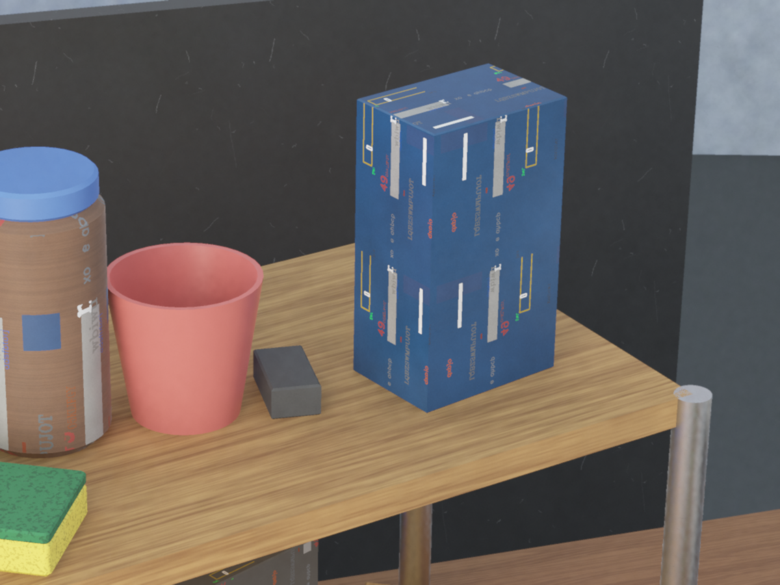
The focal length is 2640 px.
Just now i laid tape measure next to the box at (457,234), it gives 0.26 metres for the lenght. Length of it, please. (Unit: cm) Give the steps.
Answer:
Physical size ≈ 26.0 cm (as stated)
There's nothing to calculate: the length is 26.0 cm.
